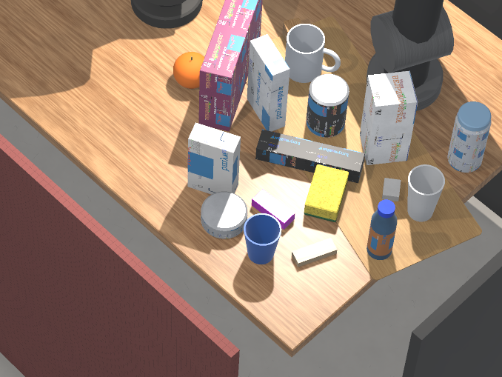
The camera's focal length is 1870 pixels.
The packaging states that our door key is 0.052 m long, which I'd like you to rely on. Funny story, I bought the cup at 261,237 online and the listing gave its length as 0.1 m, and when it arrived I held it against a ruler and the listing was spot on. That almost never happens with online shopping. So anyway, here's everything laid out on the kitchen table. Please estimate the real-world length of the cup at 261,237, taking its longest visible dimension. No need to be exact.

0.1 m

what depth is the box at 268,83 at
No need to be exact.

3.8 m

